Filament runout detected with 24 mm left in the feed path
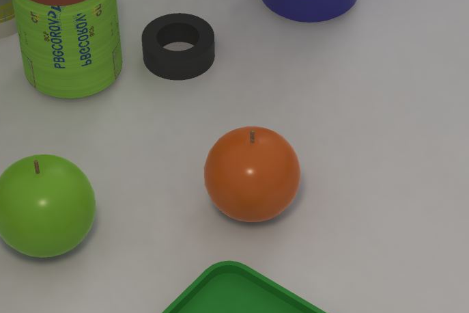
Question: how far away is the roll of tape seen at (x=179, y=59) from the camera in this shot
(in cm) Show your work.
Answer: Real span ≈ 5.3 cm
Edges: (142, 48), (213, 45)
Span in pixels = sqrt((213 - 142)^2 + (48 - 45)^2) = 71 px
Focal length ≈ 1350 px
Depth = focal length * real span / span in pixels = 1350 * 5.3 / 71 = 100.8 cm
